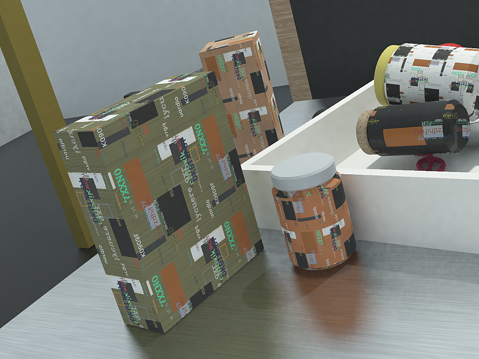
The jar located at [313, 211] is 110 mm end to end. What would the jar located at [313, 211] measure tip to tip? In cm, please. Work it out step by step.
Real size = 11.0 cm (from the question)
No estimate is needed, so the answer is 11.0 cm.
